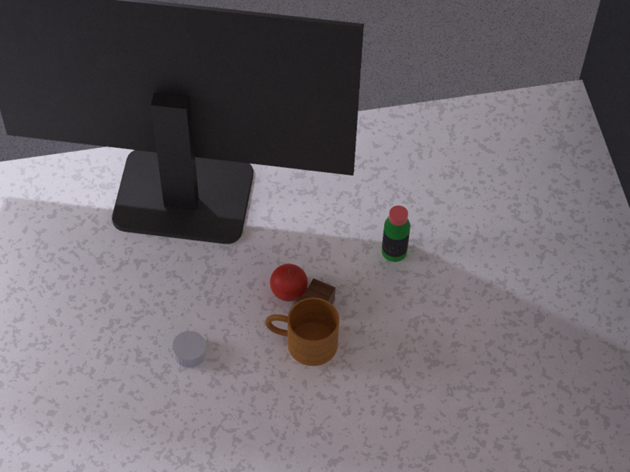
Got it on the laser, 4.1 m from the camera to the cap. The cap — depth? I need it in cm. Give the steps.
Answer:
Distance ≈ 410.0 cm (given)
Answer: 410.0 cm
